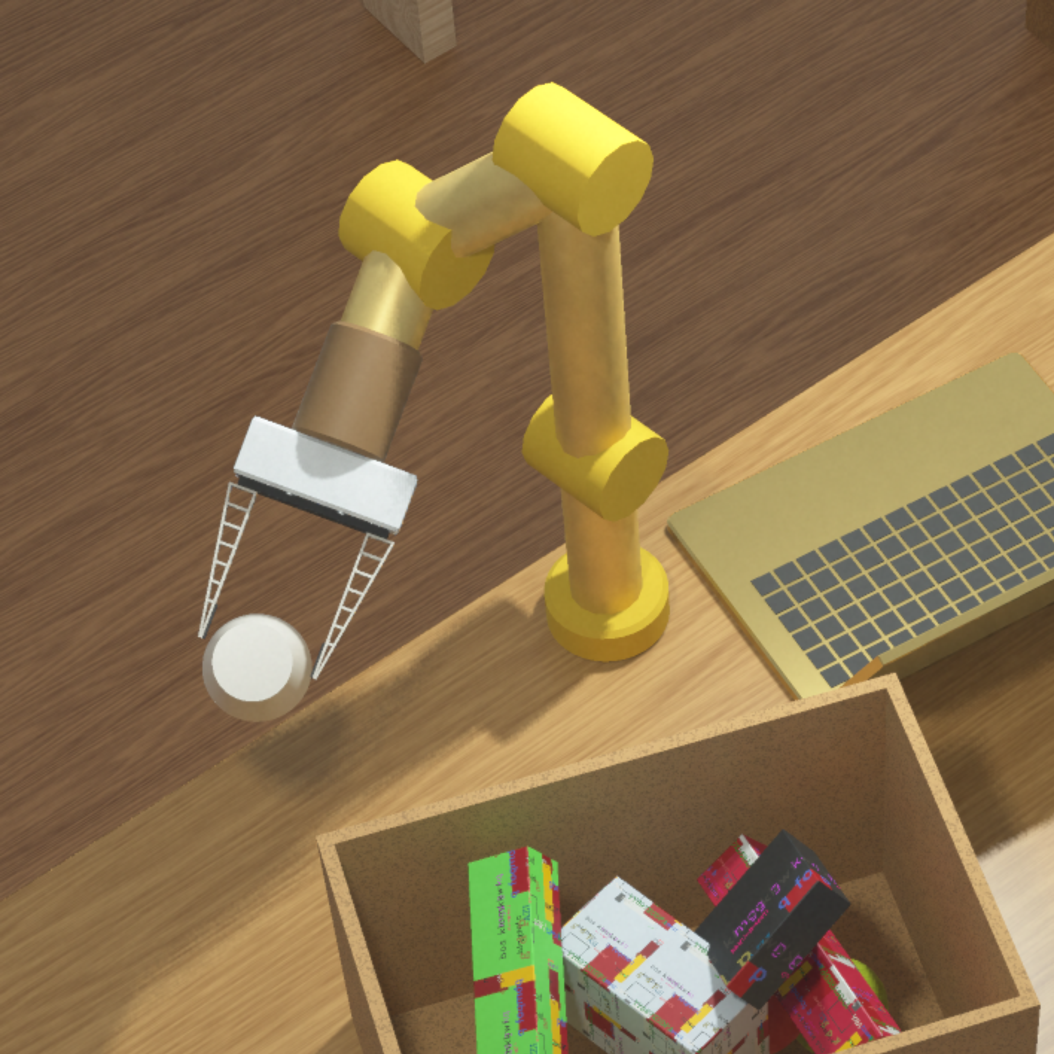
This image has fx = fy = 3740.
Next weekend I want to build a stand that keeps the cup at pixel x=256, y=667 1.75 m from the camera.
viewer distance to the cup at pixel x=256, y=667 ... 2.3 m
